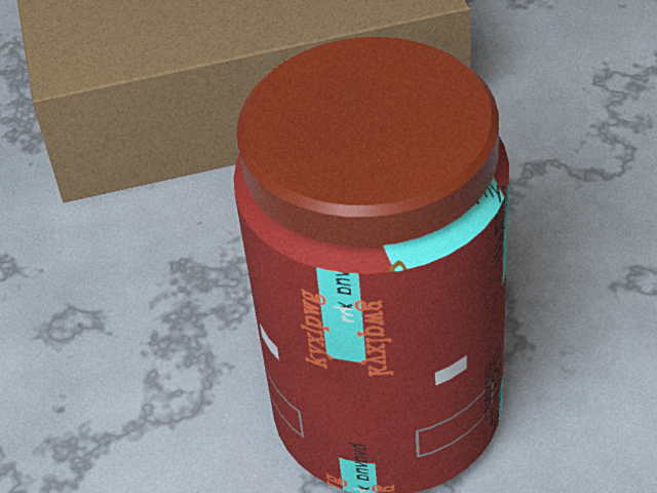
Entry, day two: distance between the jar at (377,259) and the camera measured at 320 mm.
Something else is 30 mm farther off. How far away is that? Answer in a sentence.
That would be 350 mm.
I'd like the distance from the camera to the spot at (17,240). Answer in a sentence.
The distance between the lens and the spot at (17,240) is 474 mm.
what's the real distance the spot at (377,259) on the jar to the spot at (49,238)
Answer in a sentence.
Measured in 3D, the distance from the spot at (377,259) on the jar to the spot at (49,238) is 186 mm.
